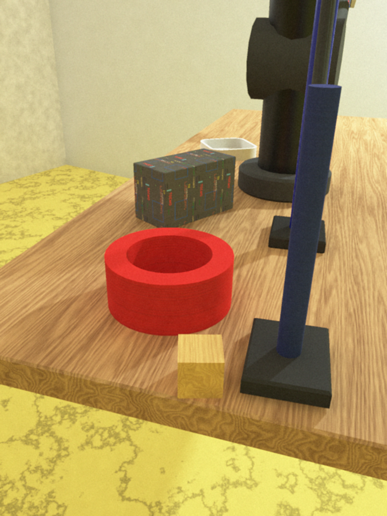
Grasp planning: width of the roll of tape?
My estimate is 4.2 inches.
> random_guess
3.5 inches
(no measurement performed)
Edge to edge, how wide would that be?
Close to 4.2 inches.
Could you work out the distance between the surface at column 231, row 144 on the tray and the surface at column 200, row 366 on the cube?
~28.6 inches
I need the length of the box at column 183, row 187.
My estimate is 5.4 inches.
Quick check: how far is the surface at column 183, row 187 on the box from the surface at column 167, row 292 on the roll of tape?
I get 9.3 inches.
